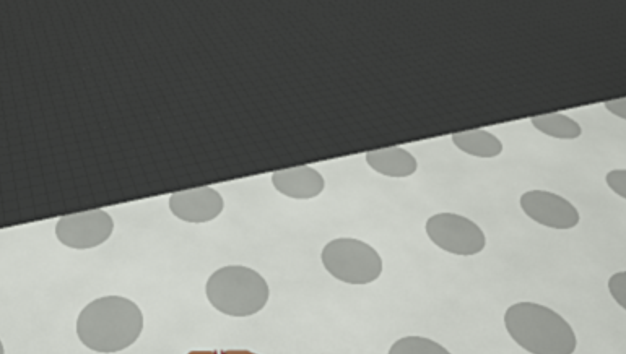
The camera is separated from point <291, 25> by 211.9cm.
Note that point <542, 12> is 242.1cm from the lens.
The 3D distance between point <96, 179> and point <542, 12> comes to 180cm.
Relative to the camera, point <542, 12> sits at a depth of 242.1cm.
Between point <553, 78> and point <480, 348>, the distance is 193.9cm.
